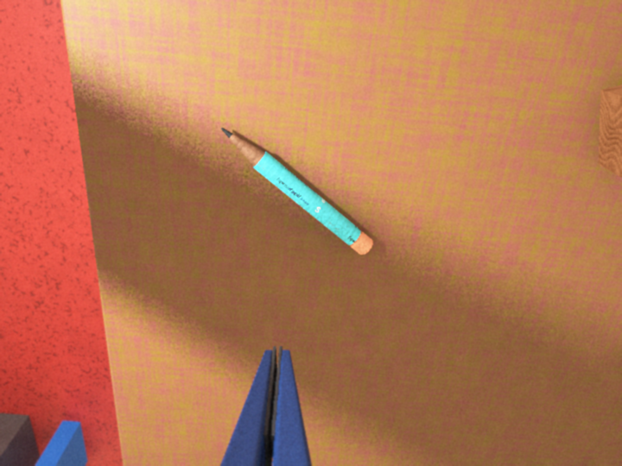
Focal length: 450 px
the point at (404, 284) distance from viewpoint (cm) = 31
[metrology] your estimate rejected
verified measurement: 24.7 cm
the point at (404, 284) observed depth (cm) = 24.7
